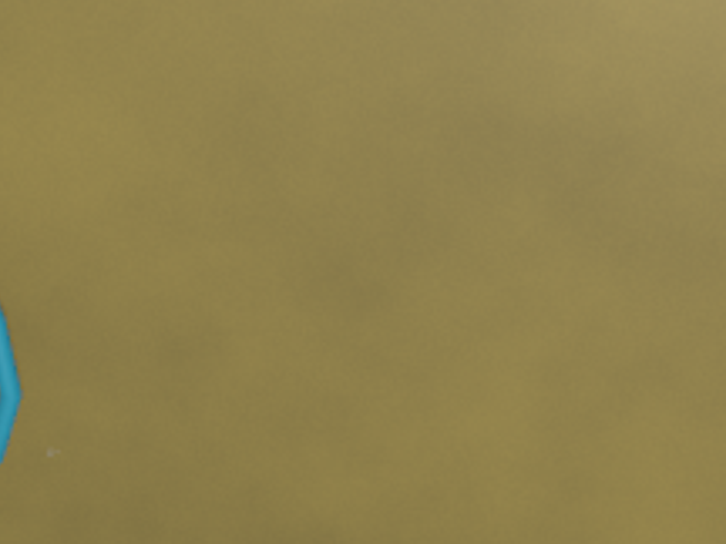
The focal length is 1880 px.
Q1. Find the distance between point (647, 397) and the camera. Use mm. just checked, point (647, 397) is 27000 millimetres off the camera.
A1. I think there's been a mix-up: it looks like 343 millimetres, not 27000 millimetres.

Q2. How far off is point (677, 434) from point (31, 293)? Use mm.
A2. Approximately 121 millimetres

